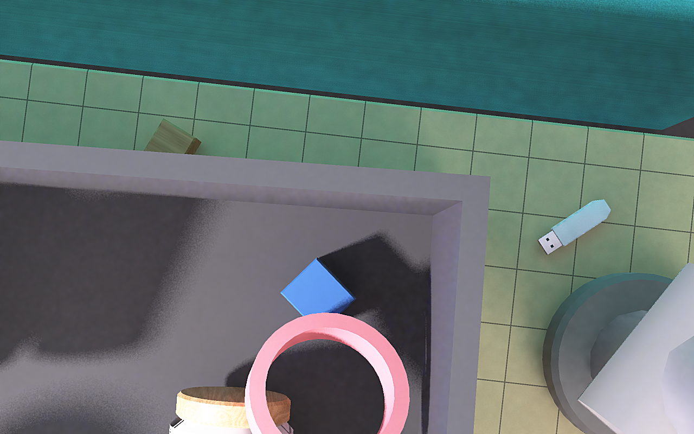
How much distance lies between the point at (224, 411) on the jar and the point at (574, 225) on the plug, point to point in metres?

0.258 m or so.

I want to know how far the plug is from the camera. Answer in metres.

Approximately 0.655 m.

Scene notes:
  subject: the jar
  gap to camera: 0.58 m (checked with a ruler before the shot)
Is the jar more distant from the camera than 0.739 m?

no

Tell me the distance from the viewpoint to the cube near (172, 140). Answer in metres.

0.639 m.

